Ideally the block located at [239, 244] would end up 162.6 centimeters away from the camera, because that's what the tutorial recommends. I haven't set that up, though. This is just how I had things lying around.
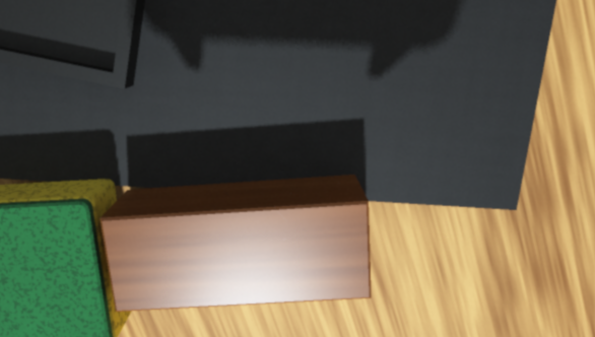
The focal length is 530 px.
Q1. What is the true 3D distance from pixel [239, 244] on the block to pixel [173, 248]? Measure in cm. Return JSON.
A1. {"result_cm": 2.6}

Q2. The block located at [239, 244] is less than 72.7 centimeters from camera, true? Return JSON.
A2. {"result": true}

